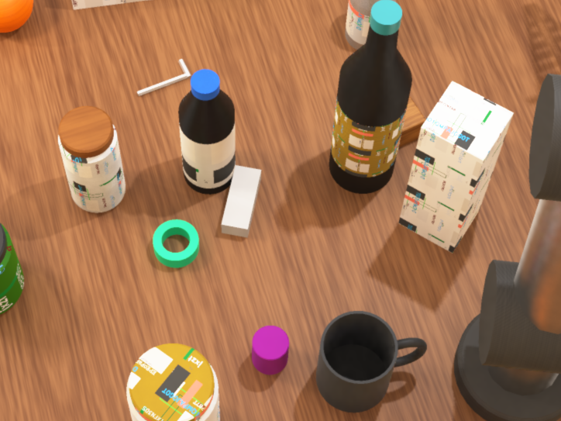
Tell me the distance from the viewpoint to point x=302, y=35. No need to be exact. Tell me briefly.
It's 1.6 meters away.

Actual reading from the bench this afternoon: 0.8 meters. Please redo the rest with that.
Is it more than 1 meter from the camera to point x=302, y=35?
No

